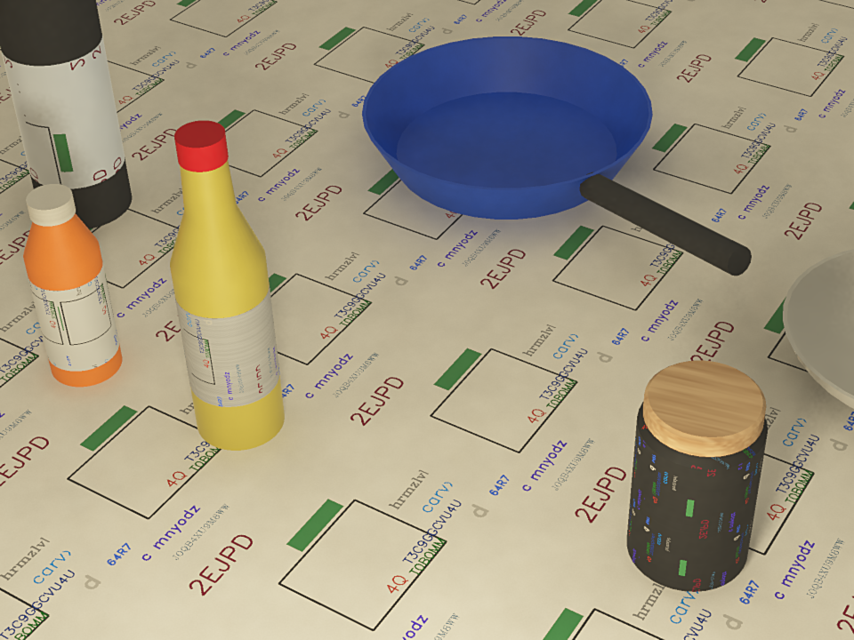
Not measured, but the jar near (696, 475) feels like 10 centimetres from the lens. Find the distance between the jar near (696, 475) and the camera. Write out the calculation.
Physical span ≈ 7.2 cm
Endpoints: (633, 469), (759, 483)
Span in the image = √((759 − 633)² + (483 − 469)²) = 127 px
Focal length ≈ 1510 px
Distance from the camera = focal length × physical span ÷ span in the image = 1510 × 7.2 ÷ 127 = 85.6 cm
